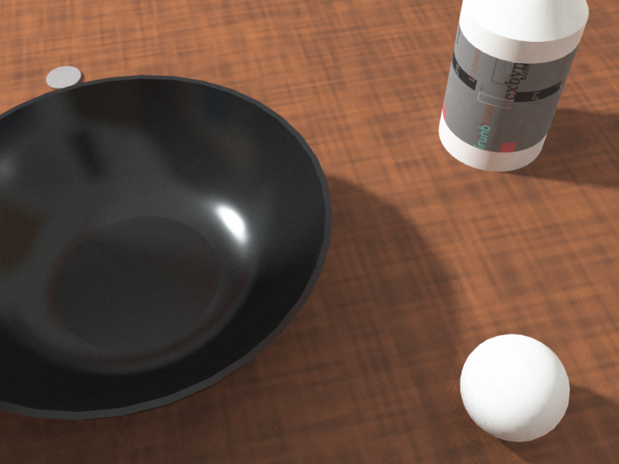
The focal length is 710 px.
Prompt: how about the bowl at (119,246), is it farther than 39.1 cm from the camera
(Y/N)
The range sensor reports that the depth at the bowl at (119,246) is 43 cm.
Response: Y

